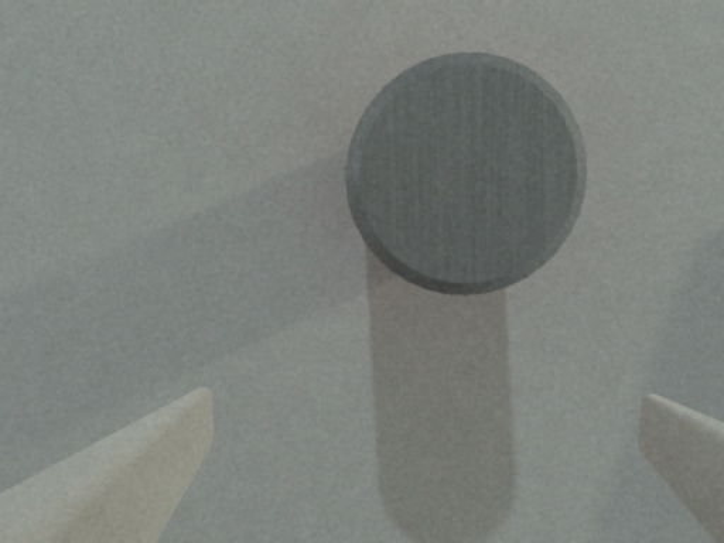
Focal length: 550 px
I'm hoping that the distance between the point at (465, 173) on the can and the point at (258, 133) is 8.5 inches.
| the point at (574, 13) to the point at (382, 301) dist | 6.4 inches. |
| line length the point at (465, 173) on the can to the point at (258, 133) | 5.9 inches. |
